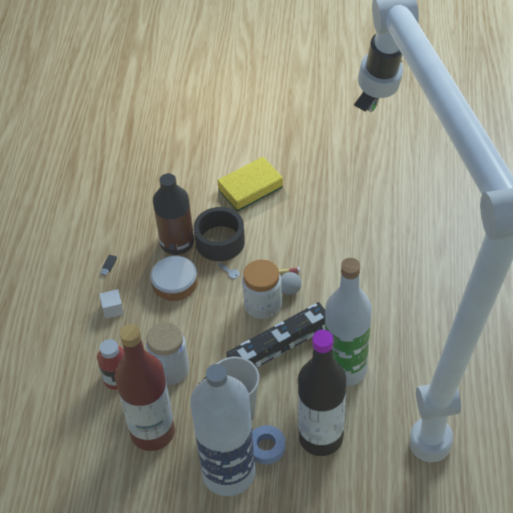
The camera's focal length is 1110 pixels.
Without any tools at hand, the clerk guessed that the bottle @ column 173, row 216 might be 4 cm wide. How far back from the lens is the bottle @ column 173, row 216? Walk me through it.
Real size ≈ 6.3 cm
Edges: (156, 216), (190, 211)
Size in the image = √((190 − 156)² + (216 − 211)²) = 34 px
Depth = focal length × real size / size in the image = 1110 × 6.3 / 34 = 205.7 cm
